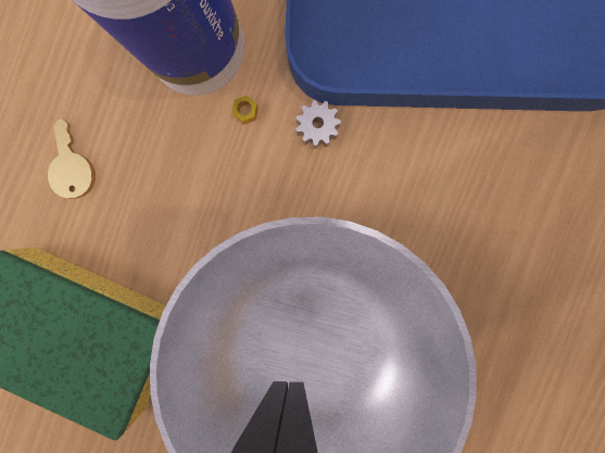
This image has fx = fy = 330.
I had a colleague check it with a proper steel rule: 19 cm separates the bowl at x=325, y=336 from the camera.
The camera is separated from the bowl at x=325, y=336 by 19 cm.
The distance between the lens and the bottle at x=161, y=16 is 12.3 cm.
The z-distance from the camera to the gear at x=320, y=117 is 18.2 cm.
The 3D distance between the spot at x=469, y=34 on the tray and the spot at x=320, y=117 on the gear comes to 9.5 cm.
